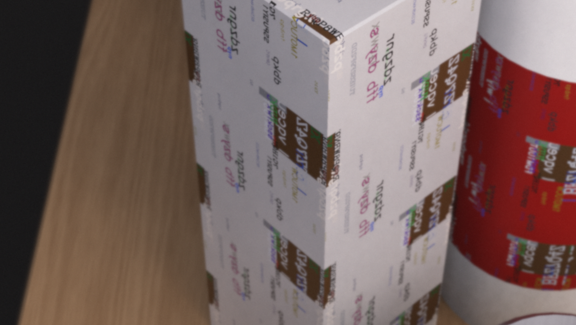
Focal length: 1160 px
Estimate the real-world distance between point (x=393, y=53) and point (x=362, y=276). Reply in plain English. That's roughly 10.4 cm.
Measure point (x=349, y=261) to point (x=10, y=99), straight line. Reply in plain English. Approximately 119.7 cm.
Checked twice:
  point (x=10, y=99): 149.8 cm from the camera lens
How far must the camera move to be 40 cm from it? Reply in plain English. It works out to 109.8 cm.
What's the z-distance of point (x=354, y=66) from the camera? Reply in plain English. The camera is 34 cm from point (x=354, y=66).
